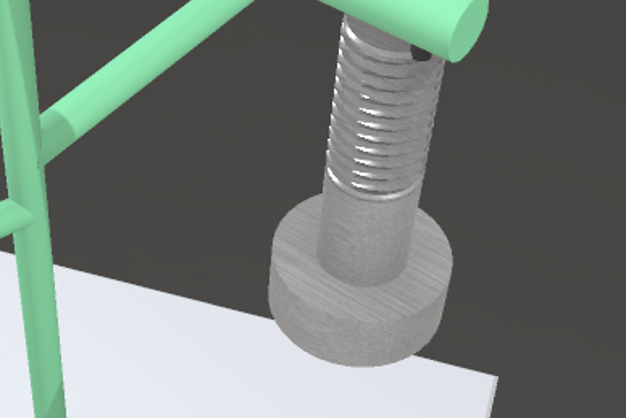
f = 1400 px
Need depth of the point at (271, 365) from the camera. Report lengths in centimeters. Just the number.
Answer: 64.8
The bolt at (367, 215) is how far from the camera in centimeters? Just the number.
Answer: 27.8
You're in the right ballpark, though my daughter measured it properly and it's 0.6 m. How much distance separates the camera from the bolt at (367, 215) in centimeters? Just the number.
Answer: 60
